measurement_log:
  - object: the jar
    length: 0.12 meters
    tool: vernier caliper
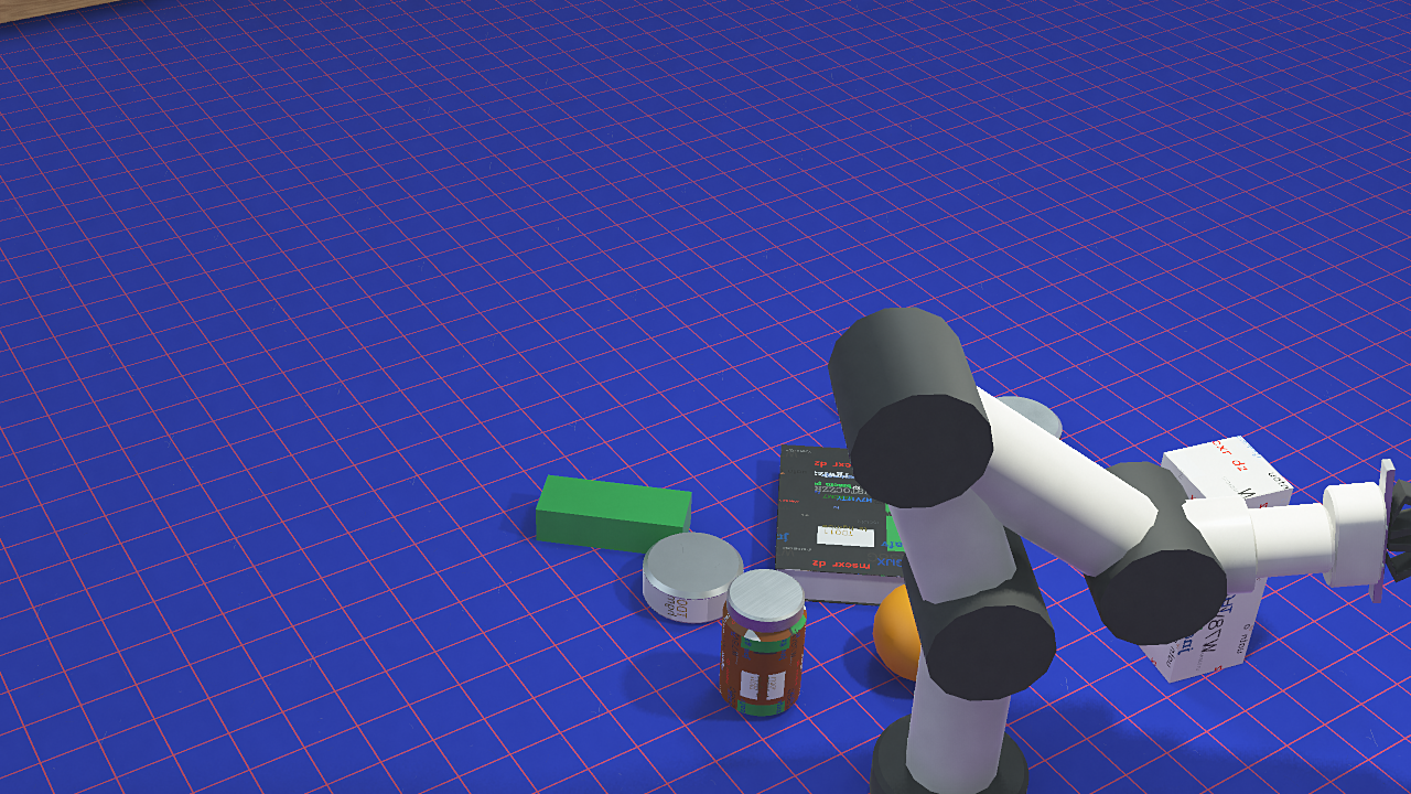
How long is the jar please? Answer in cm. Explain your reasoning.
Actual size ≈ 12.0 cm (from the question)
Answer: 12.0 cm
